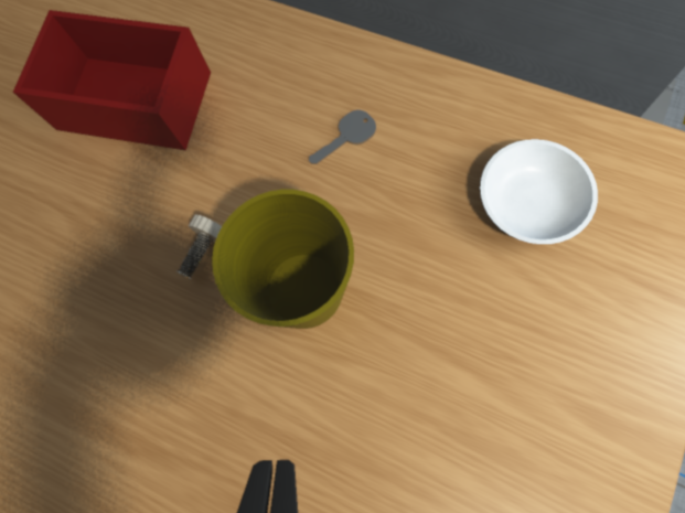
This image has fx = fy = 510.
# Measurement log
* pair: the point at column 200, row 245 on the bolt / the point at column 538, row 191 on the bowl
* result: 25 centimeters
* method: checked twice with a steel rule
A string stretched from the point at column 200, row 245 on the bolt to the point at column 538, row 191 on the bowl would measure 25 centimeters.
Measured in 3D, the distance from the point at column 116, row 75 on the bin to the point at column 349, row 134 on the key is 20.9 centimeters.
